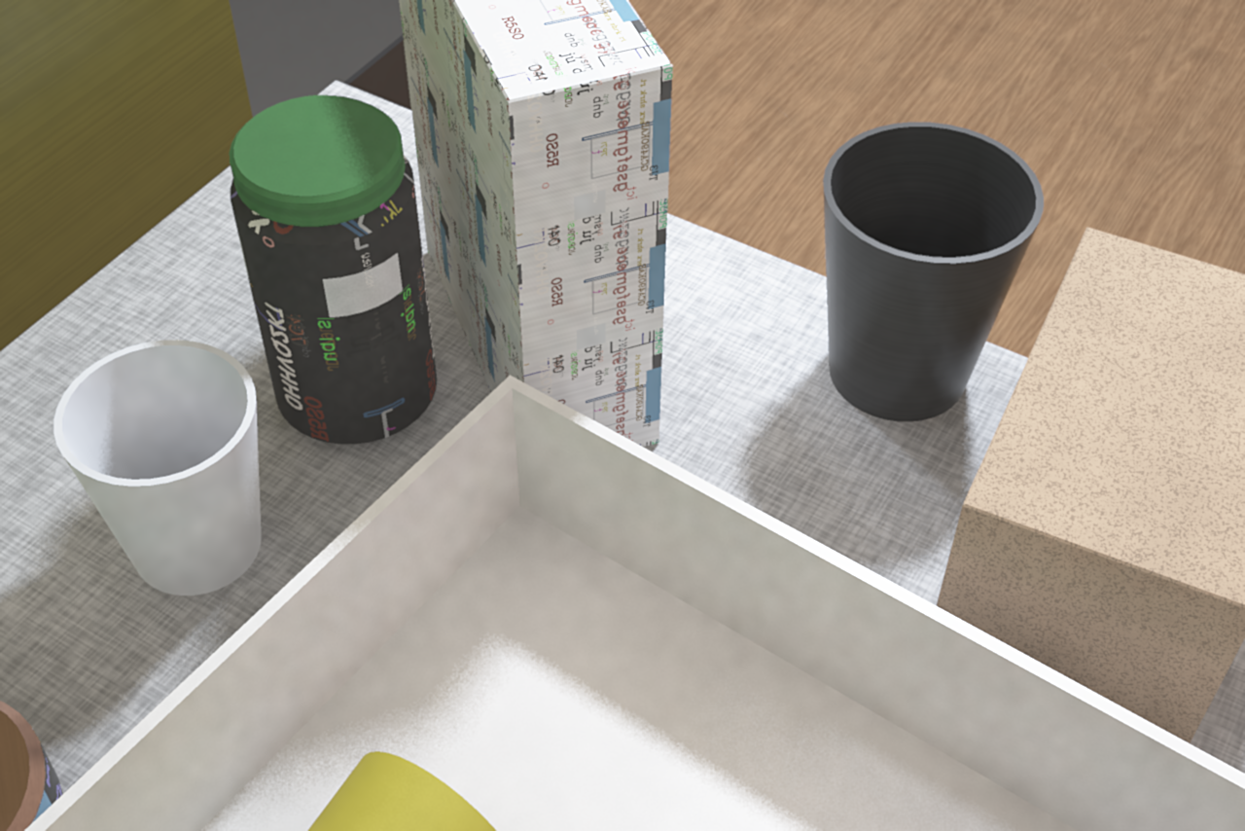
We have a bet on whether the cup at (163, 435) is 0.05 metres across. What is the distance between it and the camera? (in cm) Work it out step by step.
True size ≈ 6.8 cm
Opposite edges: (100, 513), (256, 413)
Size in the image = √((256 − 100)² + (513 − 413)²) = 185 px
Focal length ≈ 1590 px
Distance from the camera = focal length × true size / size in the image = 1590 × 6.8 / 185 = 58.4 cm
